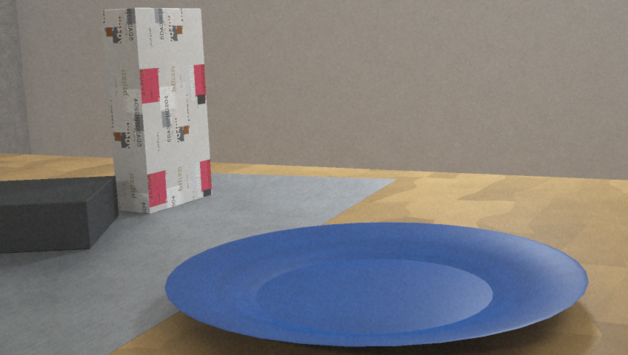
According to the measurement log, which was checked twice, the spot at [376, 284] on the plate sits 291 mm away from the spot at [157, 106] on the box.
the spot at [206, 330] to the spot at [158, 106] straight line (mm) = 304
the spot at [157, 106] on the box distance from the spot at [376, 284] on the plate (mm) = 291
